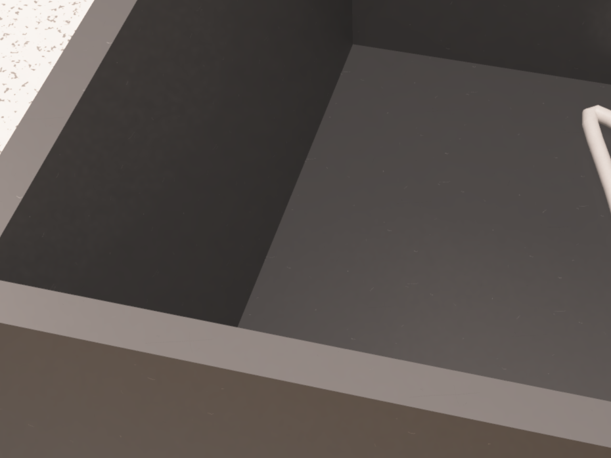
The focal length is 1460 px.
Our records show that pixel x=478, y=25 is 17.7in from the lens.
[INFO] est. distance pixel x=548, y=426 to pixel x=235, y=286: 7.3in
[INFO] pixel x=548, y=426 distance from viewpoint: 8.1in
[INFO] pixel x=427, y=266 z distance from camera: 15.9in
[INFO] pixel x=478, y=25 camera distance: 17.7in
